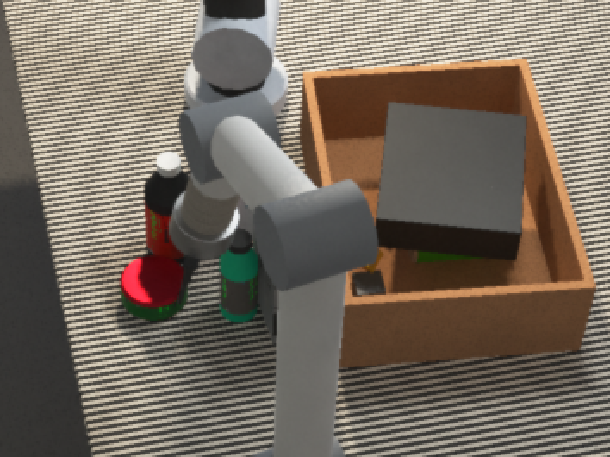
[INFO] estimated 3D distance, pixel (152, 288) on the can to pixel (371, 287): 0.27 metres
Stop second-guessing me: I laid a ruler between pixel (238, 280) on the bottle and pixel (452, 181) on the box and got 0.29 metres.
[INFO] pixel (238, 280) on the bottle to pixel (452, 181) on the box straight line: 0.29 metres
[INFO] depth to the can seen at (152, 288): 2.05 metres
